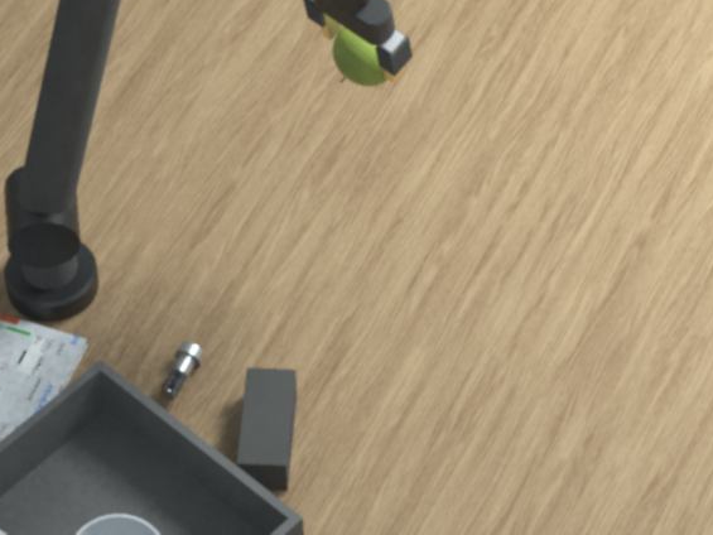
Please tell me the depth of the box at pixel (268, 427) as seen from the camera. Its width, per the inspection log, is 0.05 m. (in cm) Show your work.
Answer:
Actual span ≈ 5.0 cm (from the question)
Edges: (241, 426), (292, 431)
Span in pixels = √((292 - 241)² + (431 - 426)²) = 51 px
Focal length ≈ 3220 px
Depth = focal length × actual span / span in pixels = 3220 × 5.0 / 51 = 315.7 cm
